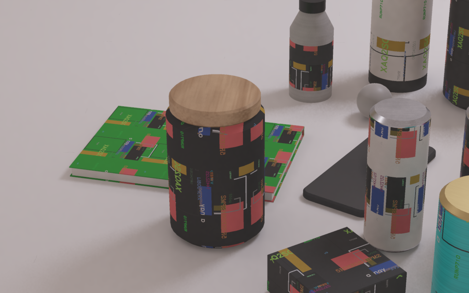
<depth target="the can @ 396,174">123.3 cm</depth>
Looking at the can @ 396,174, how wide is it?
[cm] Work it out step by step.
Depth = 123.3 cm (as stated)
Edge pixels: (366, 173), (426, 176)
Apparent size = √((426 - 366)² + (176 - 173)²) = 60 px
Focal length ≈ 1130 px
True size = depth · apparent size / focal length = 123.3 · 60 / 1130 = 6.5 cm
